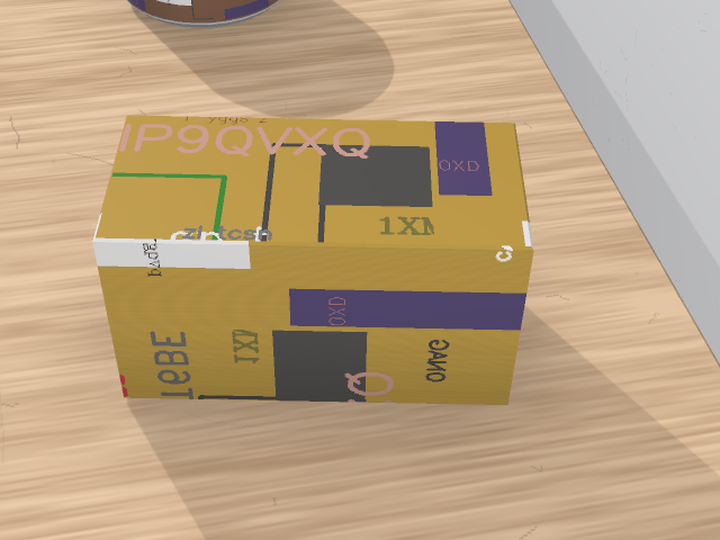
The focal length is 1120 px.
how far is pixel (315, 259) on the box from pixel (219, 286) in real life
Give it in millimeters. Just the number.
31
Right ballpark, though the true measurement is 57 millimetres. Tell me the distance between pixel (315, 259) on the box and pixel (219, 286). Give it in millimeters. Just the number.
57
